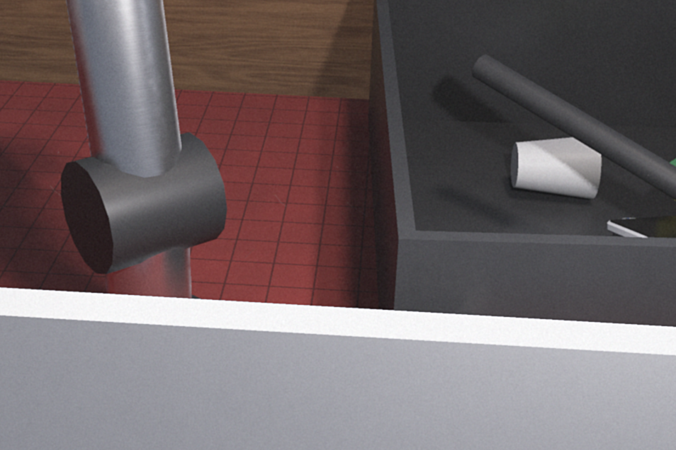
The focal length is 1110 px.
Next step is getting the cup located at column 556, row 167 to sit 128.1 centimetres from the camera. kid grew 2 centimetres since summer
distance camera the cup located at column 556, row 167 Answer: About 113.9 centimetres.
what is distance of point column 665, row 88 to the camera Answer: About 132.6 centimetres.
